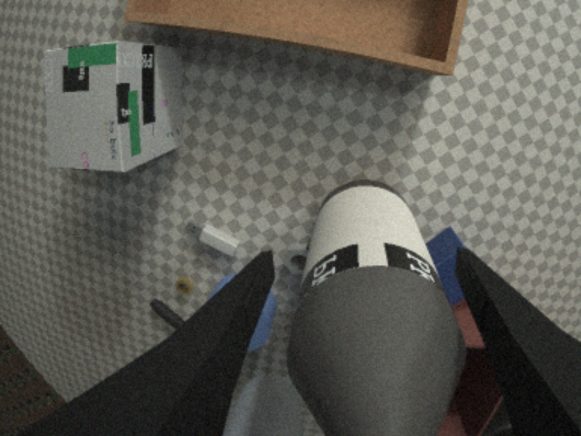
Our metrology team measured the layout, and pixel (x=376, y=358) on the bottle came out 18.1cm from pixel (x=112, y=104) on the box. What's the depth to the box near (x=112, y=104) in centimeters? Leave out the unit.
19
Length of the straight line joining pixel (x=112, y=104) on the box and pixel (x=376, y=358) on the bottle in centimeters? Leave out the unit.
18.1
